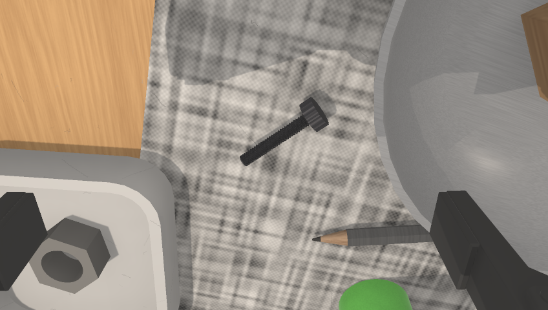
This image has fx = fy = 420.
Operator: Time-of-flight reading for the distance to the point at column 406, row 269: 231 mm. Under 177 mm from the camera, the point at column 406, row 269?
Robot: no
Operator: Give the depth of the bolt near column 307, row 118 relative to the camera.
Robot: 178 mm
